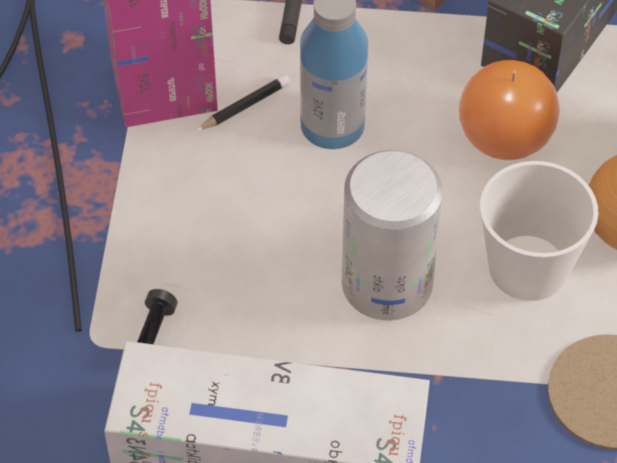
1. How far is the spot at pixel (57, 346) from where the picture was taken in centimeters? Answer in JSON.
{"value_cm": 129.3}
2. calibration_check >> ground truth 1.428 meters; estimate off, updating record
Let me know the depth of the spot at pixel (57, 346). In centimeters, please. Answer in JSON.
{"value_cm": 142.8}
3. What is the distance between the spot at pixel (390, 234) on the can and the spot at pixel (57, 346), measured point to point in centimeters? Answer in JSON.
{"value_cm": 28.6}
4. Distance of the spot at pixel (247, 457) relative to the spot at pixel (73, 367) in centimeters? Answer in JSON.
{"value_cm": 18.3}
